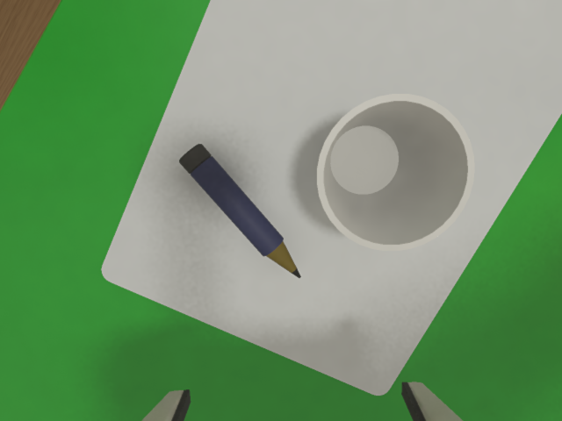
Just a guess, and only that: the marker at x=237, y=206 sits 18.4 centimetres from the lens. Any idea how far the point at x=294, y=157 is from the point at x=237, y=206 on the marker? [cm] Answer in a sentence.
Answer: The vector from the point at x=237, y=206 on the marker to the point at x=294, y=157 has a length of 4.8 centimetres.
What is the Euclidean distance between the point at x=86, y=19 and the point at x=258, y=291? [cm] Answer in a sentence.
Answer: The direct distance between the point at x=86, y=19 and the point at x=258, y=291 works out to 19.8 centimetres.
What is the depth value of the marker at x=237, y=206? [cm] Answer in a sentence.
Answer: The marker at x=237, y=206 sits 23.2 centimetres from the camera.
